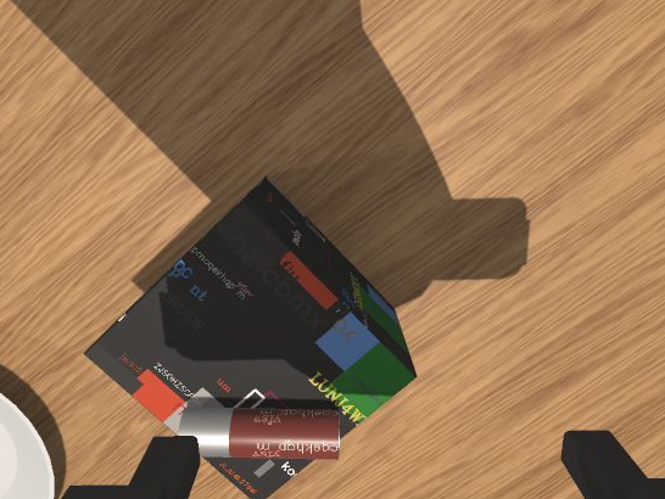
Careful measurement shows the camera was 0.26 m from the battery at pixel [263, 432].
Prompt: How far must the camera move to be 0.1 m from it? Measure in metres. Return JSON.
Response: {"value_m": 0.16}

